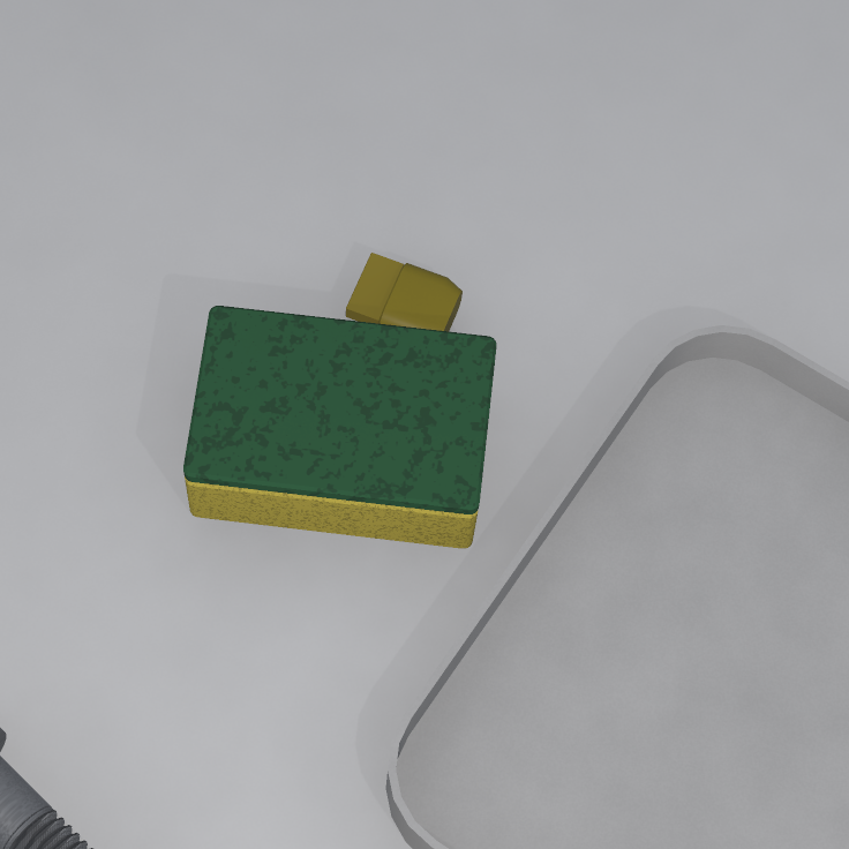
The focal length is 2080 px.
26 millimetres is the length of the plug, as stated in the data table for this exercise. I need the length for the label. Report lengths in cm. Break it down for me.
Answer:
True span = 2.6 cm (from the question)
Answer: 2.6 cm
